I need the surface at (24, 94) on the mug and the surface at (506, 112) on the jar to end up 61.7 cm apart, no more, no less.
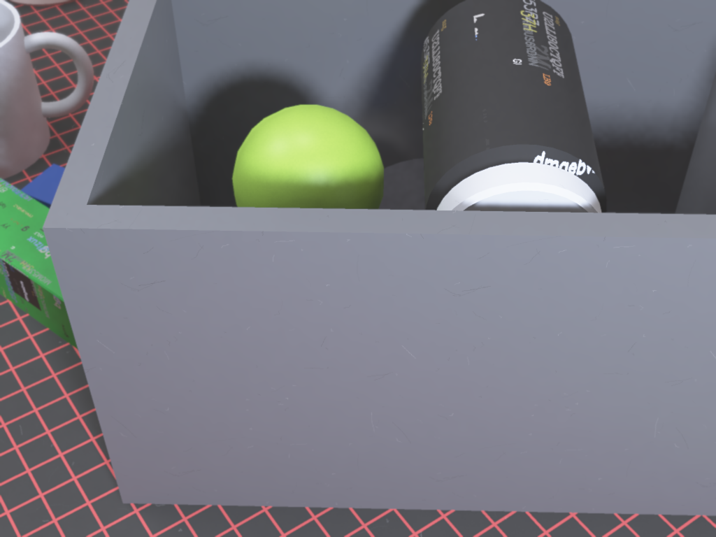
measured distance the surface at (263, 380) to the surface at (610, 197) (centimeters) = 26.5
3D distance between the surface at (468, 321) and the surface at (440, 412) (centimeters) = 5.5
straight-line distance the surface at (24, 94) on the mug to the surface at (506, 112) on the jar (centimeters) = 35.8
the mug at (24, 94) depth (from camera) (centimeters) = 62
